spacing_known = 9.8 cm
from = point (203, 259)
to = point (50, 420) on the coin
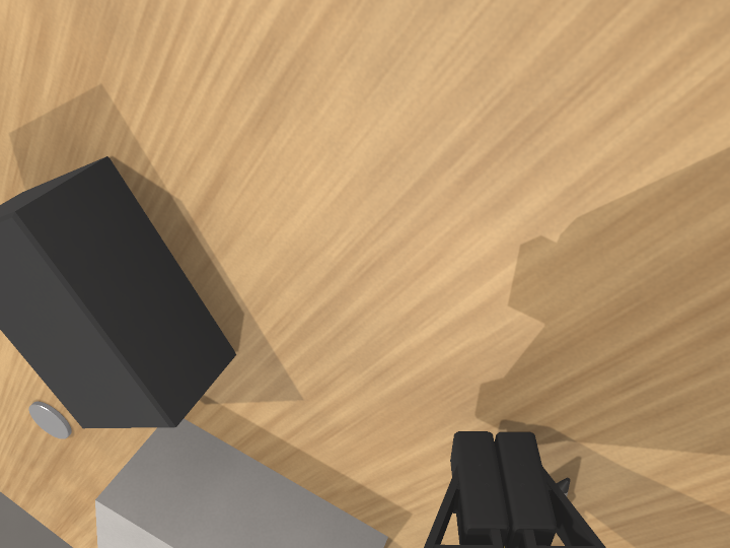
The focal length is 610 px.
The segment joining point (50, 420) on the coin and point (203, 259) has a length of 9.8 cm.
